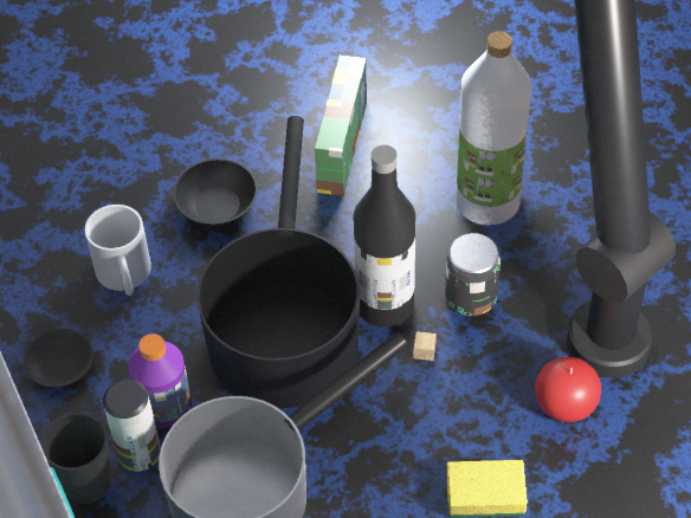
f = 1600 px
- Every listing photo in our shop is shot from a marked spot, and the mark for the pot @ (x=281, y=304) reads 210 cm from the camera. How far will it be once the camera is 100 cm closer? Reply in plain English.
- It works out to 110 cm.
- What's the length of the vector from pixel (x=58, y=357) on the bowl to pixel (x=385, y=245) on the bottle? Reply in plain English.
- As the crow flies, pixel (x=58, y=357) on the bowl to pixel (x=385, y=245) on the bottle is 46 cm.
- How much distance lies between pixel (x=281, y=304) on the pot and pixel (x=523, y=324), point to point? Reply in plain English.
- As the crow flies, pixel (x=281, y=304) on the pot to pixel (x=523, y=324) is 32 cm.
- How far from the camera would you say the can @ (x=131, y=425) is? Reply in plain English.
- Along the camera's viewing axis, the can @ (x=131, y=425) is 187 cm out.
